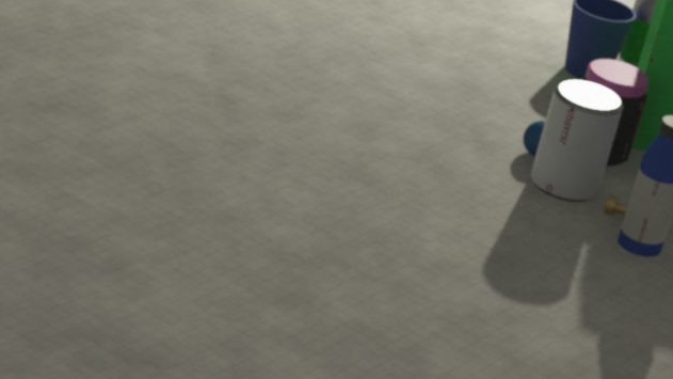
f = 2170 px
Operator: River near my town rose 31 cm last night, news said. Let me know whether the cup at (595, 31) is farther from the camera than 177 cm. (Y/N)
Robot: Y
